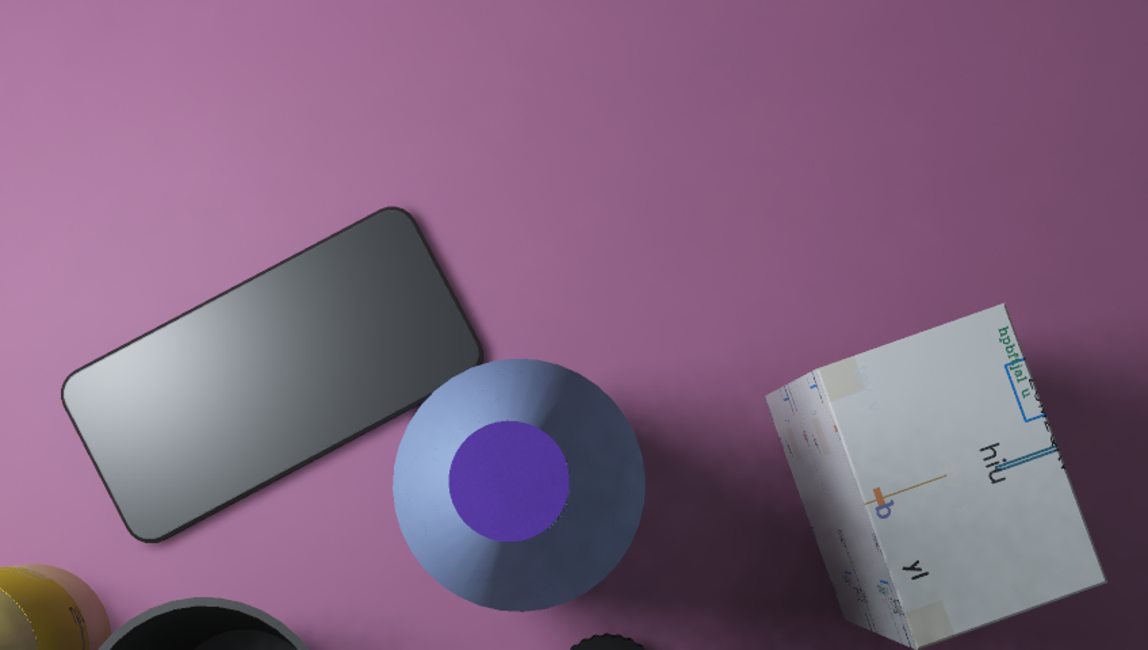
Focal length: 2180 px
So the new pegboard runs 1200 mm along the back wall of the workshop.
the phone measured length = 152 mm
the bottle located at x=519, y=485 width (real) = 75 mm
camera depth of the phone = 835 mm
